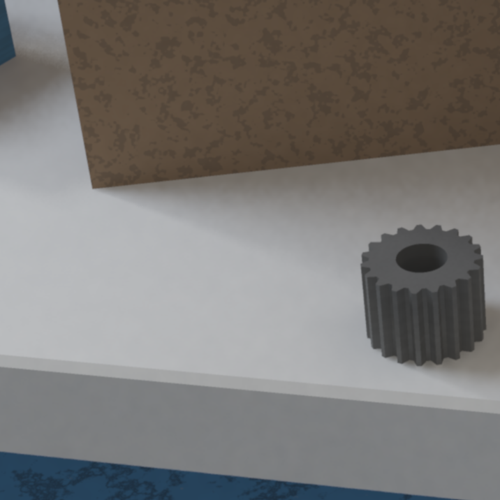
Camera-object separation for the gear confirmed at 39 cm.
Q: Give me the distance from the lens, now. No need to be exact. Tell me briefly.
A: The camera is 39 cm from the gear.
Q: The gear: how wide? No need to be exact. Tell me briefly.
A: 3 cm
